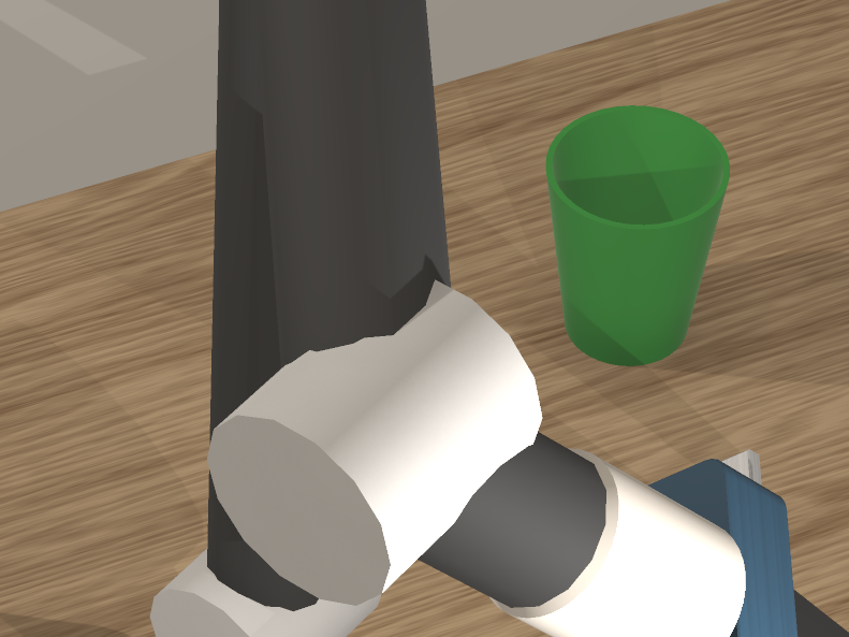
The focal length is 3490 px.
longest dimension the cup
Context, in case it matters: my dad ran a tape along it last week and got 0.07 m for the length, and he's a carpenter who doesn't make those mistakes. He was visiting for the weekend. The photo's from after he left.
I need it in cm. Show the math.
Actual span = 7.0 cm (as stated)
Answer: 7.0 cm
